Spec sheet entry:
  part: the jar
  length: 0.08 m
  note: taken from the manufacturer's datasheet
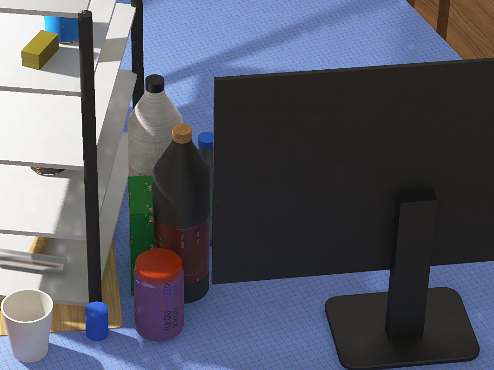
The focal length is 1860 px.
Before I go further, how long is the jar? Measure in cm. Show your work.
Physical size ≈ 8.0 cm (given)
No estimate is needed, so the answer is 8.0 cm.
